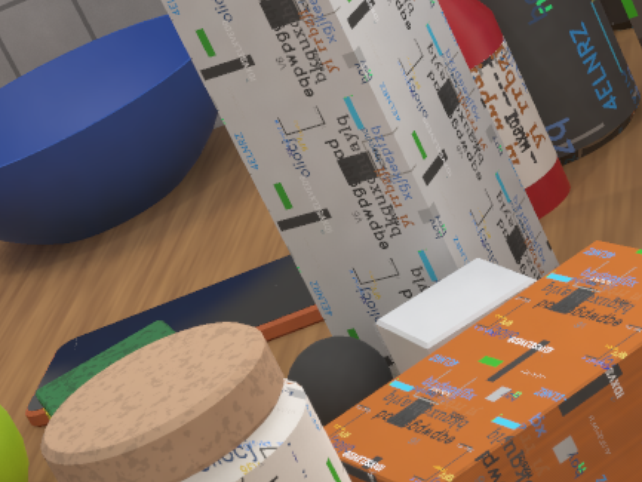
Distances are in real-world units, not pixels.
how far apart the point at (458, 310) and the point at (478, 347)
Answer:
84 mm
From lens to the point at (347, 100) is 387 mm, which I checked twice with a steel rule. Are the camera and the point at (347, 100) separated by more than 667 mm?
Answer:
no
